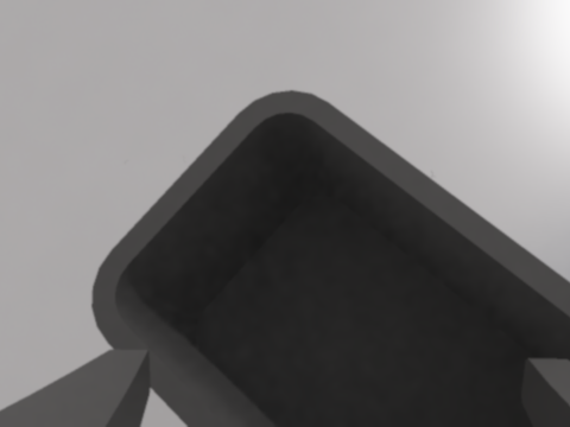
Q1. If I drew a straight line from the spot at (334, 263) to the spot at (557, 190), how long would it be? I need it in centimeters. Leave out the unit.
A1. 7

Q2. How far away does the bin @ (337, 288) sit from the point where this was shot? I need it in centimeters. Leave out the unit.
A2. 21.5

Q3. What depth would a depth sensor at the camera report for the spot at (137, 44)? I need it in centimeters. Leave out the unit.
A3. 25.8

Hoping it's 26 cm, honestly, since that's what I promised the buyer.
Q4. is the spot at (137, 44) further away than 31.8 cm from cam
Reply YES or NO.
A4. NO

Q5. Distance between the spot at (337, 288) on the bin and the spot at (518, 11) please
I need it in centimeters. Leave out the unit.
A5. 10.8

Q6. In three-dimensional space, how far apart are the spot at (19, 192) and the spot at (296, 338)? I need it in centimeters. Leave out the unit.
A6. 11.1

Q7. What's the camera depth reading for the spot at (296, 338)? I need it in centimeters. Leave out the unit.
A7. 21.3

